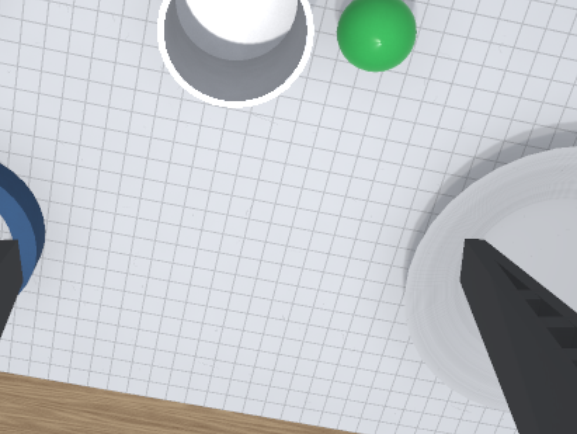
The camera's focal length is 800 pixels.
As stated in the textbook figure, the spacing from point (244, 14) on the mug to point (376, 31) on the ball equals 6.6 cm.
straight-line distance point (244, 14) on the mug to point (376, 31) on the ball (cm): 6.6
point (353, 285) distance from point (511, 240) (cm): 8.8
